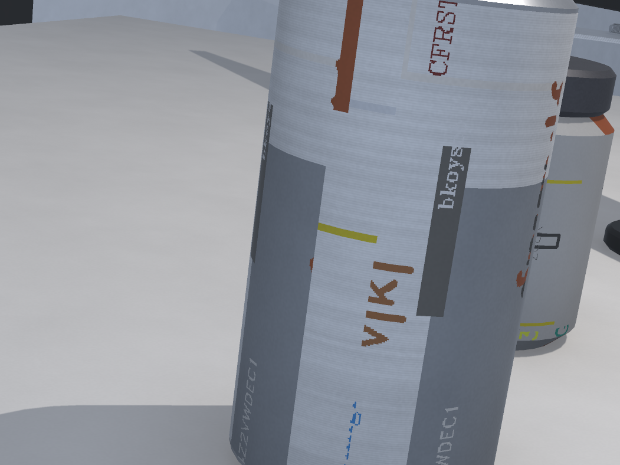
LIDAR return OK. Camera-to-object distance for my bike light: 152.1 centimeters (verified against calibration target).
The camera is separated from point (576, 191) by 35.3 centimeters.
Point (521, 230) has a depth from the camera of 24 centimeters.
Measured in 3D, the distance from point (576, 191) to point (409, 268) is 14.1 centimeters.
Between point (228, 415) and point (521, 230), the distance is 10 centimeters.
